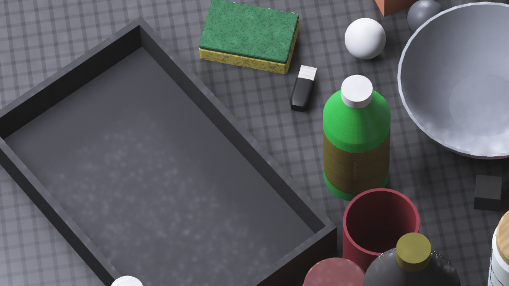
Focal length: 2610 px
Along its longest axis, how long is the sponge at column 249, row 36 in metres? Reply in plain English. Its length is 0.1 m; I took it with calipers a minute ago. The stated value is 0.1 m.
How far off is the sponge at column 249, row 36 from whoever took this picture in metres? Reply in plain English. That's 2.81 m.
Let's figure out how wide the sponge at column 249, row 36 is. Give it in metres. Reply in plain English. 0.07 m wide.
